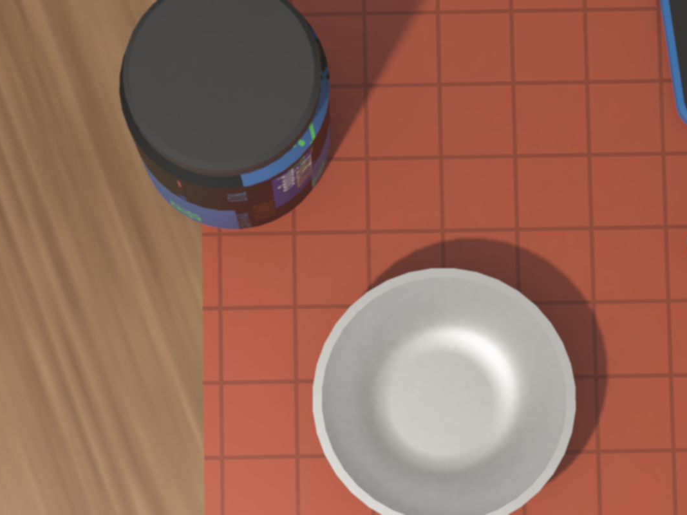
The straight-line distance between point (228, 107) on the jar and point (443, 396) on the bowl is 15.2 centimeters.
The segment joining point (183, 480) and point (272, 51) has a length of 17.2 centimeters.
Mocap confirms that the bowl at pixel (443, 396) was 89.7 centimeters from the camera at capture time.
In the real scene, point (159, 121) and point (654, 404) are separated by 21.6 centimeters, point to point.
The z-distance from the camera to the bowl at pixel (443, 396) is 89.7 centimeters.
